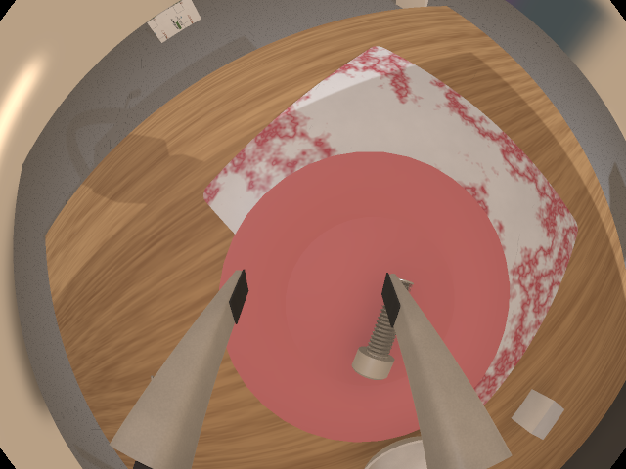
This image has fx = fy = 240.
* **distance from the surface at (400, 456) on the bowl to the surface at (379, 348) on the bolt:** 15.1cm.
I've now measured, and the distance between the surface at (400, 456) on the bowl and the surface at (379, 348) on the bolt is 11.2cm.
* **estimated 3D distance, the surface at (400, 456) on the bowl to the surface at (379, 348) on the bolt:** 11.2cm.
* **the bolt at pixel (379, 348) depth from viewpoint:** 11.8cm.
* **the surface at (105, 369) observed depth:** 15.1cm.
